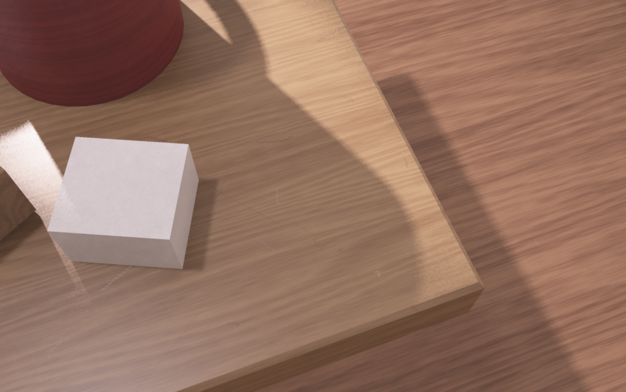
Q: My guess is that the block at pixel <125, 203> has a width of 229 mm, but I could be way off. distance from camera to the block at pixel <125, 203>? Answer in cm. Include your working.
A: Physical span ≈ 4.4 cm
Edge pixels: (57, 197), (193, 207)
Span in pixels = √((193 − 57)² + (207 − 197)²) = 136 px
Focal length ≈ 640 px
Distance = focal length × physical span / span in pixels = 640 × 4.4 / 136 = 20.7 cm
